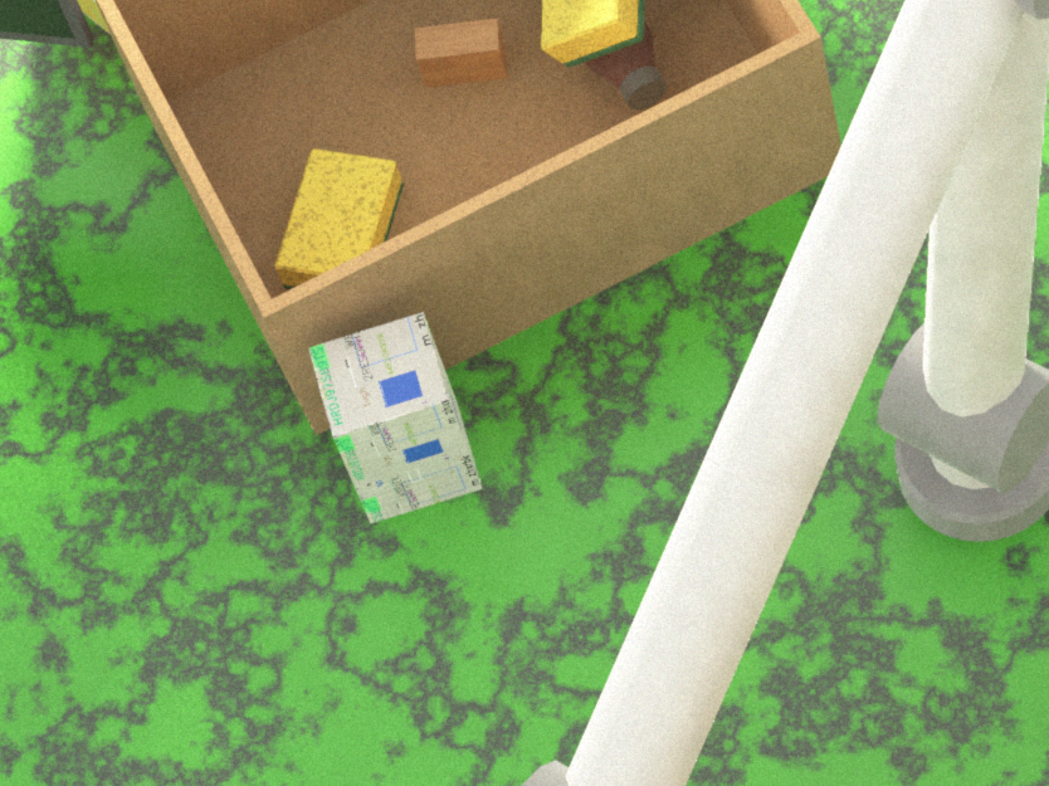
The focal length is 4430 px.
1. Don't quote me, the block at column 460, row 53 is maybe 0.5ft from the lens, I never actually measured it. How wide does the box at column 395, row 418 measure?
0.3ft.
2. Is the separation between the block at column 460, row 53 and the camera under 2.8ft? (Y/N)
N.
